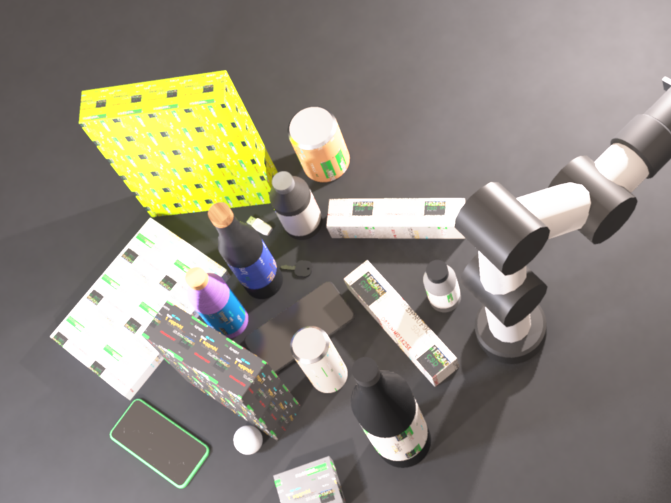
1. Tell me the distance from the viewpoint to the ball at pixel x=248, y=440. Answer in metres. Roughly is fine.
1.5 meters.
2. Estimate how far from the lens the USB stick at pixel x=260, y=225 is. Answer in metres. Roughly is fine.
1.7 meters.
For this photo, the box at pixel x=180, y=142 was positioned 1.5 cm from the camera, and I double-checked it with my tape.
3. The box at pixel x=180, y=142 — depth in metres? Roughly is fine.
I think there's been a mix-up: it looks like 1.5 meters, not 1.5 cm.
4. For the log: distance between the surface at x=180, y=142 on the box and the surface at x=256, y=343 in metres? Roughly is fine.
0.3 meters.
